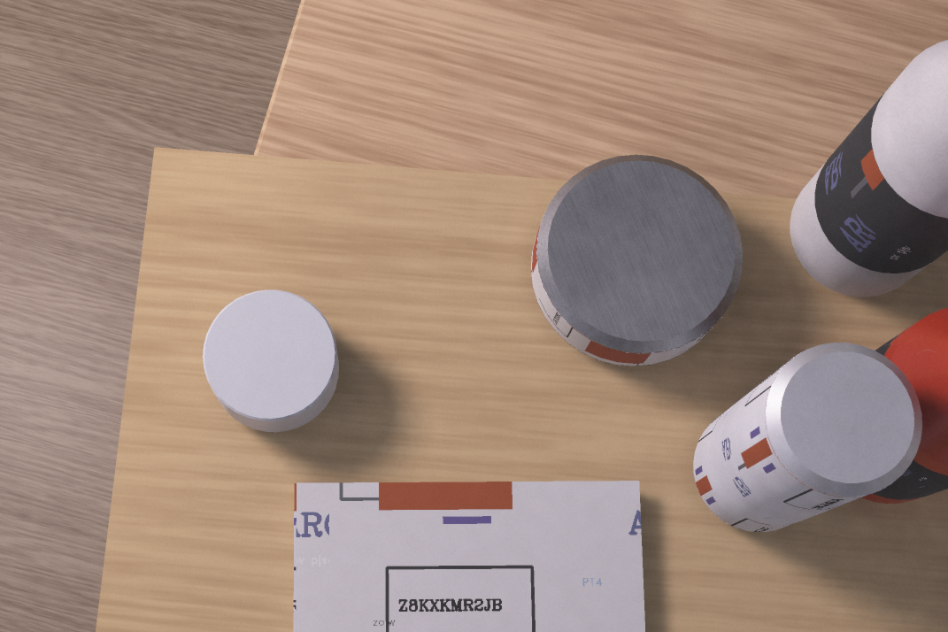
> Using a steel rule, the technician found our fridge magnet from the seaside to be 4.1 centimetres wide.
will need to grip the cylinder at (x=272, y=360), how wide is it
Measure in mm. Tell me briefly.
Maybe 54mm.
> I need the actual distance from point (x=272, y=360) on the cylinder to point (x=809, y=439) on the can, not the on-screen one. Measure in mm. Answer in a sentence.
It comes to 220mm.
